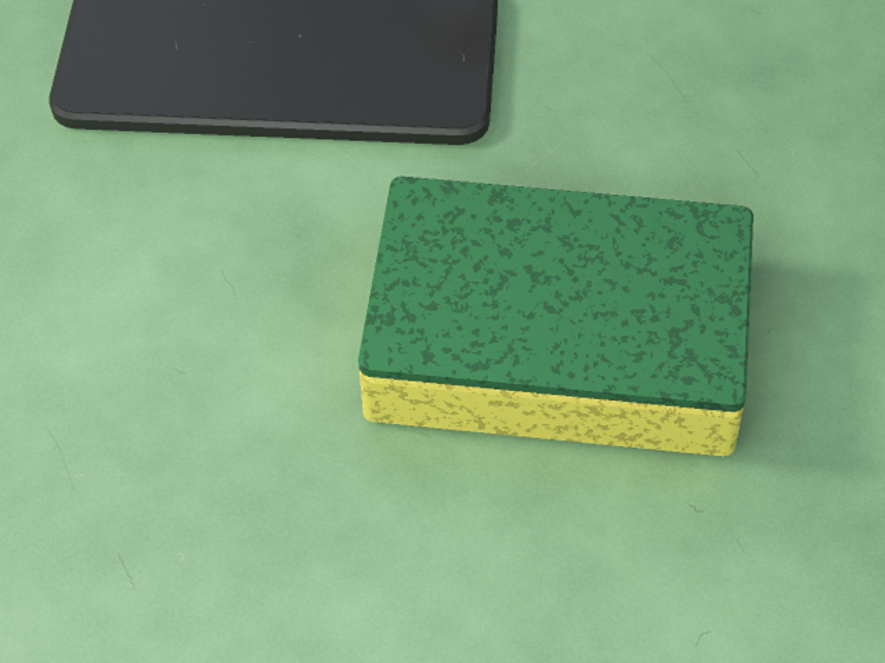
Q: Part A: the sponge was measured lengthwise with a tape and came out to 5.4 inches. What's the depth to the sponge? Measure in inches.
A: The depth is 26.7 inches.
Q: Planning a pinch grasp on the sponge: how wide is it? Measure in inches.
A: 3.8 inches
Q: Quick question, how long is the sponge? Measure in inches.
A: 5.4 inches end to end.
